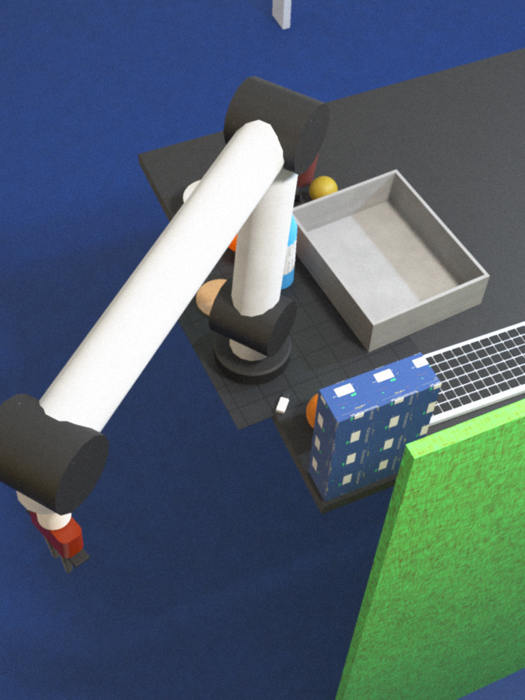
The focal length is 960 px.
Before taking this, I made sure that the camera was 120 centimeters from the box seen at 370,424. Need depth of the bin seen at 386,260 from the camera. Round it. 159 centimeters from the camera.
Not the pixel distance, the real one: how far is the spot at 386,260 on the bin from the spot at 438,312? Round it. Straight line: 15 centimeters.
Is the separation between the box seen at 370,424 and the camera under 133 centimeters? yes
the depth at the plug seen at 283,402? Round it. The depth is 141 centimeters.
